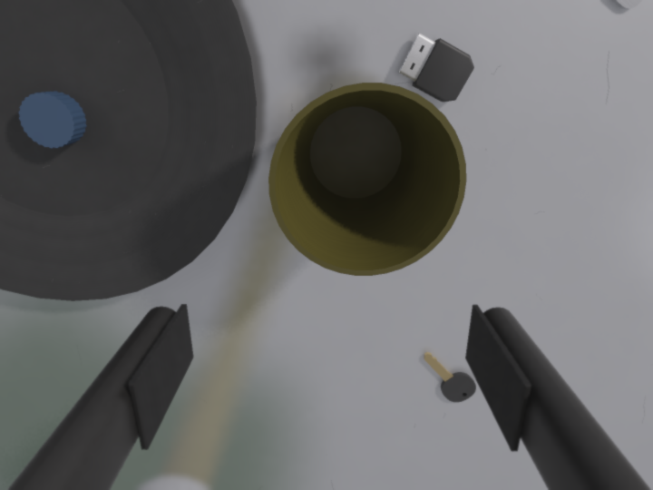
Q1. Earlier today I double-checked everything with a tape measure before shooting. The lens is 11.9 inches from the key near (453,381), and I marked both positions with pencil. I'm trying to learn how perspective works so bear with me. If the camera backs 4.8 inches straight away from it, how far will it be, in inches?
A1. 16.7 inches

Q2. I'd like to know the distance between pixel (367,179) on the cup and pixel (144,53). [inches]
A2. Approximately 5.3 inches

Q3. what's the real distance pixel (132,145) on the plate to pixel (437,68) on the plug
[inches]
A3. Approximately 6.6 inches

